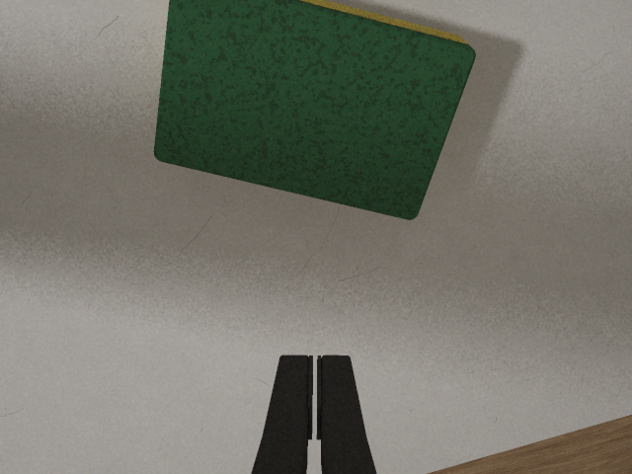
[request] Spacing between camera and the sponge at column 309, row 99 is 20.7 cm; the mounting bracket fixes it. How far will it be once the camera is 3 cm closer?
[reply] 17.7 cm
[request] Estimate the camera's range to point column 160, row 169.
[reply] 25.2 cm
